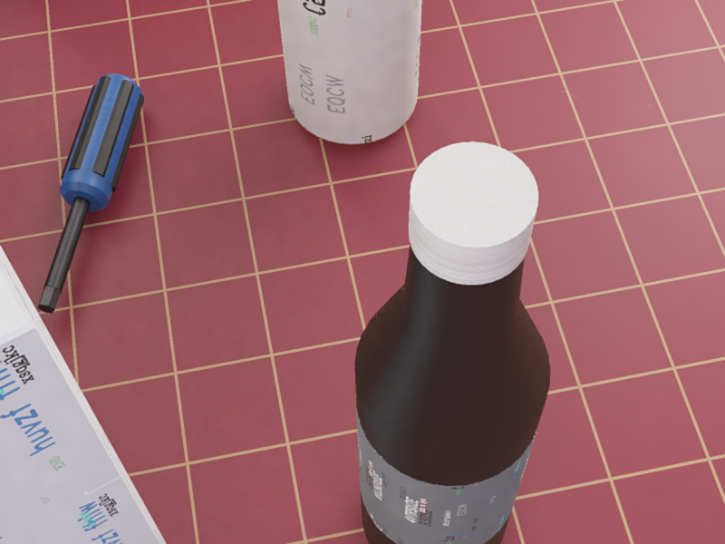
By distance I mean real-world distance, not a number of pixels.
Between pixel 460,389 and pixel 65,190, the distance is 280 mm.
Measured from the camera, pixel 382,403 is 325 mm away.
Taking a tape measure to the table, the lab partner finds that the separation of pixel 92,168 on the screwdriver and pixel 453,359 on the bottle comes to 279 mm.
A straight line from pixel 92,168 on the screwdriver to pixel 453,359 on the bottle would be 279 mm long.
